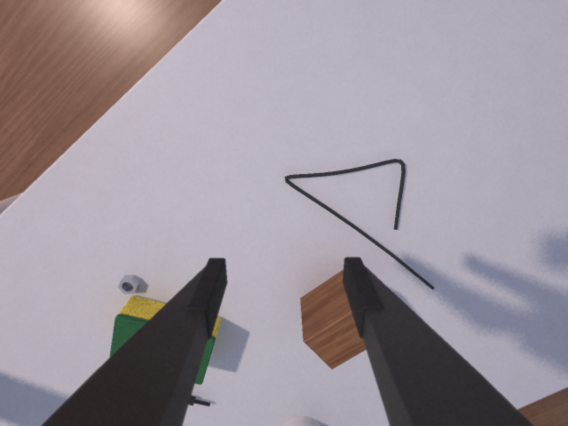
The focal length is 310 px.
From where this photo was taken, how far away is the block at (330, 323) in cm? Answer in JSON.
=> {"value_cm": 24.8}
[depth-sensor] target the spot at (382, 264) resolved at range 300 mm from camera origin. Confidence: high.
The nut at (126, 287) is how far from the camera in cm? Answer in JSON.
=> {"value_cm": 30.7}
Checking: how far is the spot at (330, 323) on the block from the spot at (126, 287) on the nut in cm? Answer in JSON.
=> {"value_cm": 20.1}
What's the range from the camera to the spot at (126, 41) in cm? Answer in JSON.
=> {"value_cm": 82}
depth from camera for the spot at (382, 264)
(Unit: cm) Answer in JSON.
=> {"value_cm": 30}
